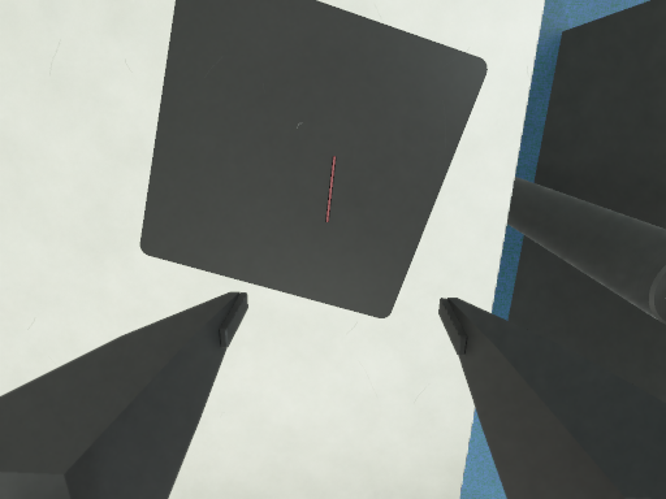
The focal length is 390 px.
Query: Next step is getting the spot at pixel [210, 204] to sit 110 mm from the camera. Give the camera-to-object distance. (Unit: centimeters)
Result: I'd say 38.3 centimeters.
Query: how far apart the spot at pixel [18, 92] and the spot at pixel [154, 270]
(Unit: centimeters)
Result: ~19.8 centimeters
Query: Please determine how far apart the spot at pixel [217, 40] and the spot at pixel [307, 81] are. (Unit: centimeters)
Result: About 8.3 centimeters, straight-line.
